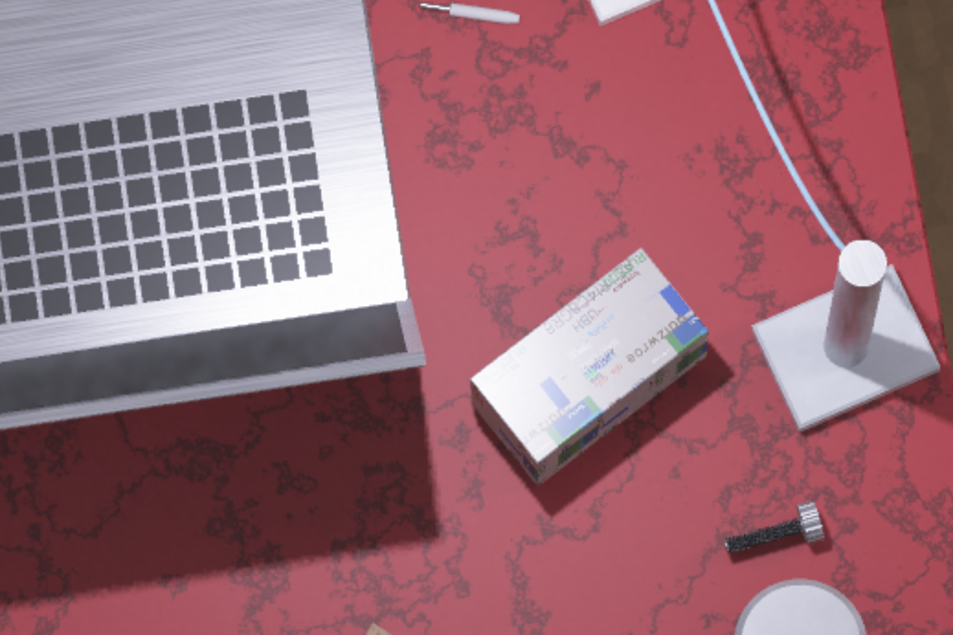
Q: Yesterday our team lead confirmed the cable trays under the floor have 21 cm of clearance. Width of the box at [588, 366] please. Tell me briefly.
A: Something like 7 cm.
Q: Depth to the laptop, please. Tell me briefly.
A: About 397 cm.
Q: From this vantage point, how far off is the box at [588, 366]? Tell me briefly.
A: The box at [588, 366] sits about 389 cm away.
